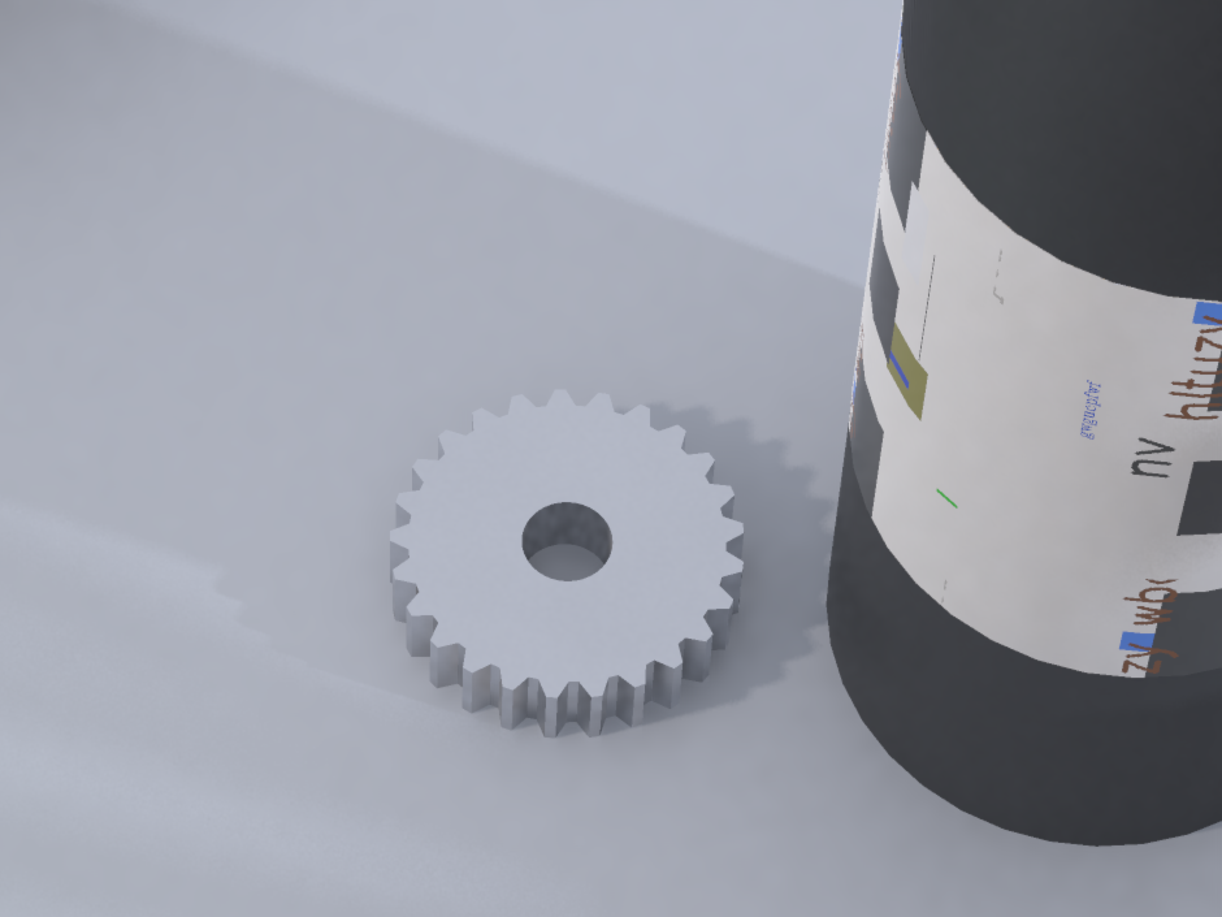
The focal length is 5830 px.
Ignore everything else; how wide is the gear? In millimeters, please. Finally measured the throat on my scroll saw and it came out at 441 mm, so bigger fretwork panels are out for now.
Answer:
40
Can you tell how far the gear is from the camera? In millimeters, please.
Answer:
655
